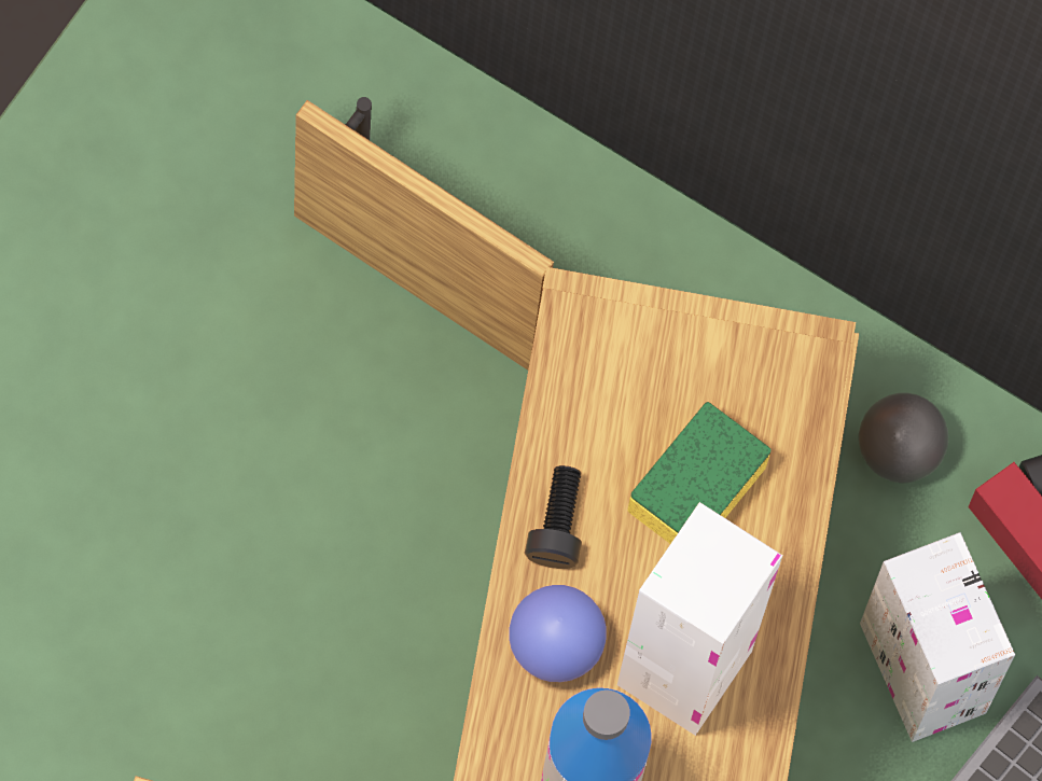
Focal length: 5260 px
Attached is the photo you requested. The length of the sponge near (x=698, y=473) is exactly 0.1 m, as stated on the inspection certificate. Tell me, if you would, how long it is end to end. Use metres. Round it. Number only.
0.1

